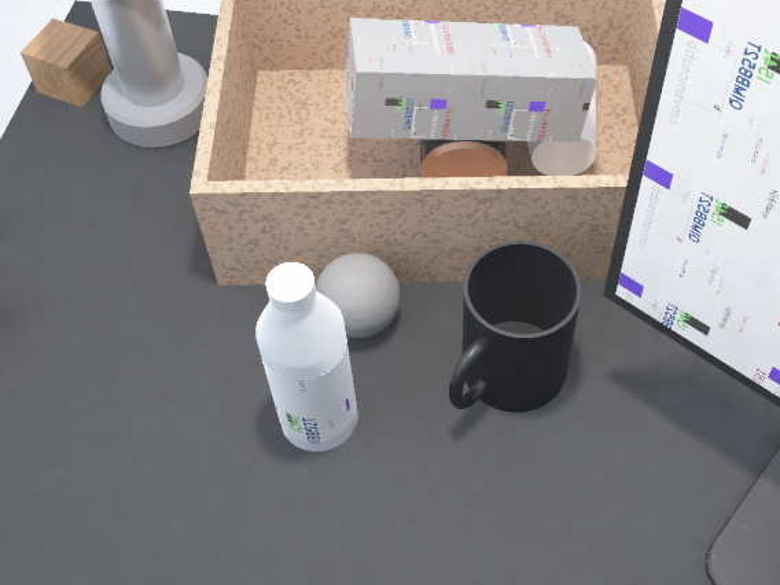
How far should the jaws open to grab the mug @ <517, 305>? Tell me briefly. I'd put it at 7.8 centimeters.
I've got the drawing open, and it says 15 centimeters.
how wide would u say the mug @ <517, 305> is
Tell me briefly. 15 centimeters
